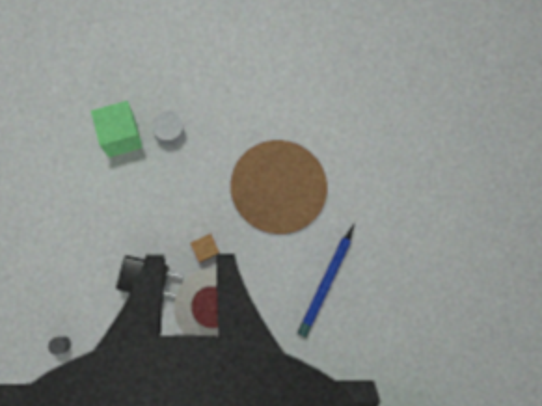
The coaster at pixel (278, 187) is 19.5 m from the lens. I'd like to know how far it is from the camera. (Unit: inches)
It looks closer to 19.5 inches, so I'd double-check that 19.5 m.
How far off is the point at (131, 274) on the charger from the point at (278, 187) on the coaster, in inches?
6.9 inches
